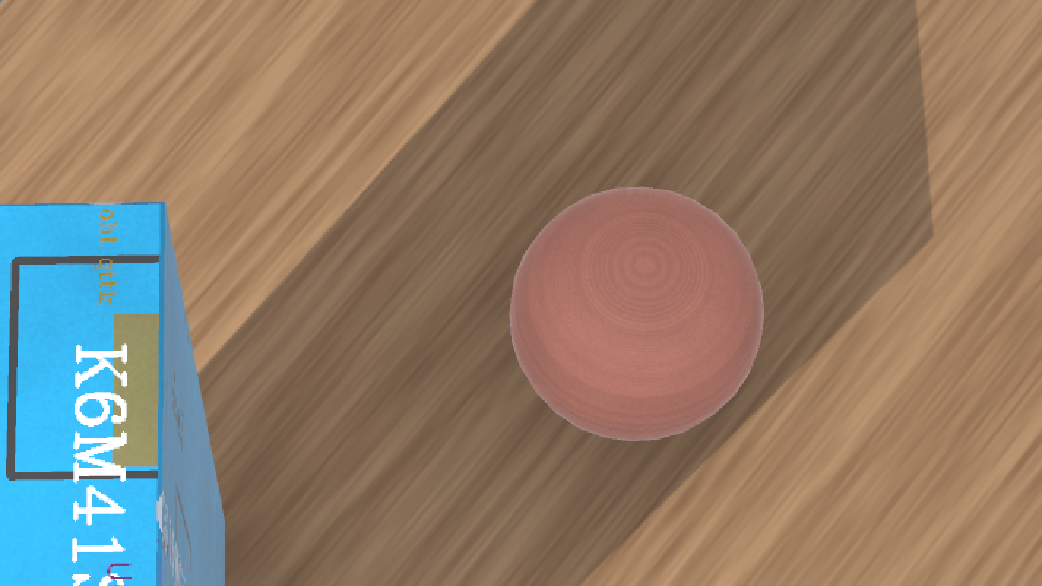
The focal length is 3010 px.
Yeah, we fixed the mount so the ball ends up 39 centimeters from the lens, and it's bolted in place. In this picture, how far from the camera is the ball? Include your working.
Distance from the camera = 39.0 cm (as stated)
No estimate is needed, so the answer is 39.0 cm.
